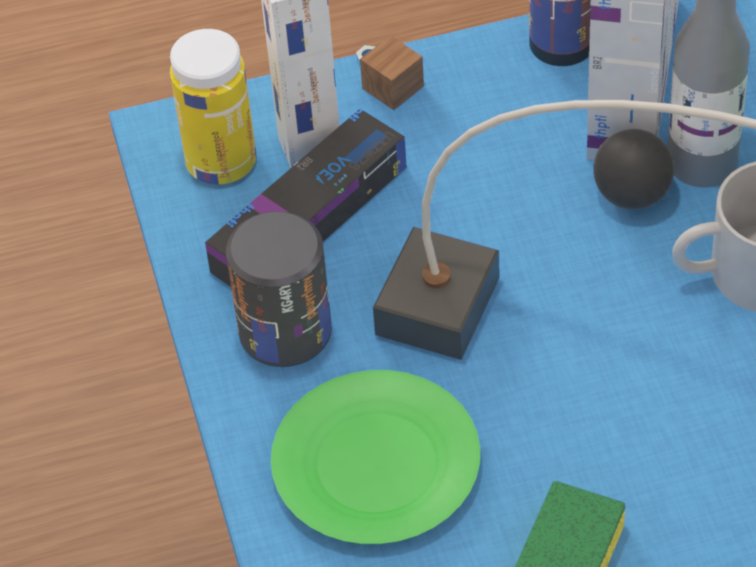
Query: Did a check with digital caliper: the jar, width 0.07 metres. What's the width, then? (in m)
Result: 0.07 metres
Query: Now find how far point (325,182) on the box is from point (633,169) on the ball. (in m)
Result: About 0.3 metres
